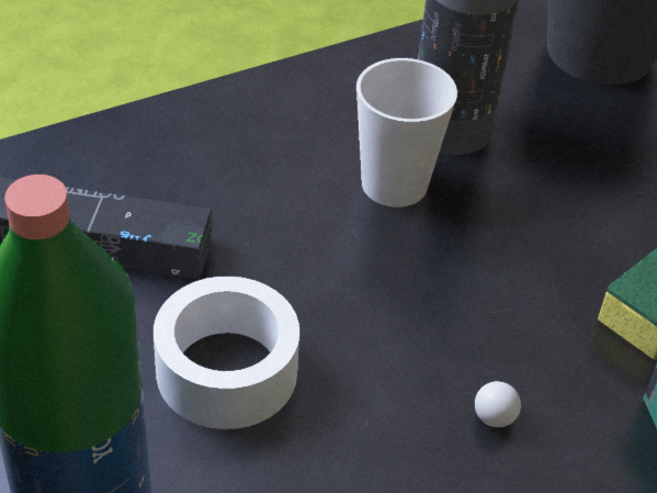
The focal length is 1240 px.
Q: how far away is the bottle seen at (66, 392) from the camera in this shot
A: about 64.8 cm
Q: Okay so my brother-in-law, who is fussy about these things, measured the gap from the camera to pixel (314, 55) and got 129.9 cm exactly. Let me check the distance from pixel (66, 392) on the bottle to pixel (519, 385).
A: about 43.4 cm
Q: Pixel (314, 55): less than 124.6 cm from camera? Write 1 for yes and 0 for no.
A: 0
